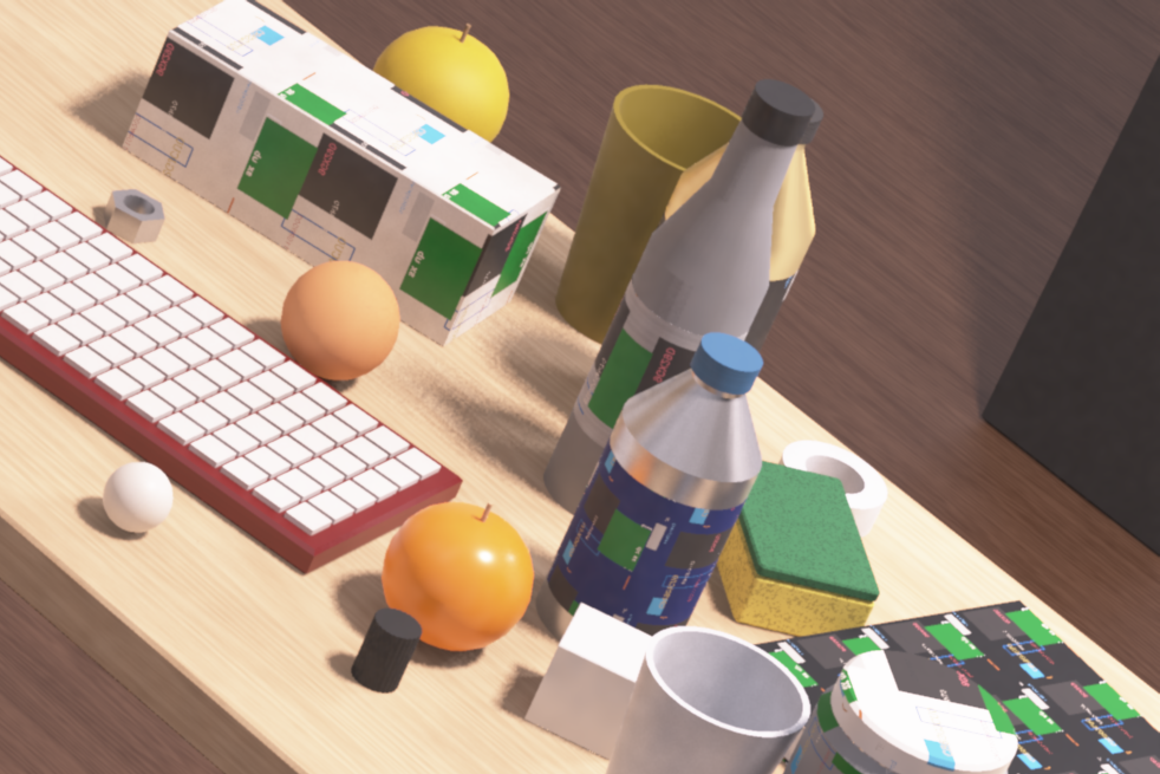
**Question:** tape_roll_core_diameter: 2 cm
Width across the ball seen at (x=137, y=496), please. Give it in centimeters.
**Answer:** It's about 3 cm across.

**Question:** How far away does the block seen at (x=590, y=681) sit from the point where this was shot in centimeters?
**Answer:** 292 cm from the camera.

